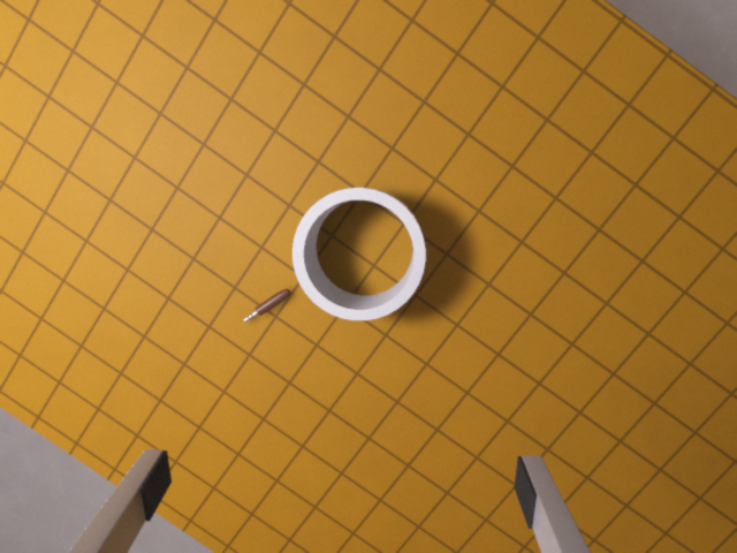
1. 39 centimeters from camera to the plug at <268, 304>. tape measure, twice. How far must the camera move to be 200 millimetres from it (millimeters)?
190 millimetres
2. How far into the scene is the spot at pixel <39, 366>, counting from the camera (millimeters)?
424 millimetres
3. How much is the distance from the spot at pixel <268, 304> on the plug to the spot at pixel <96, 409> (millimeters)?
185 millimetres
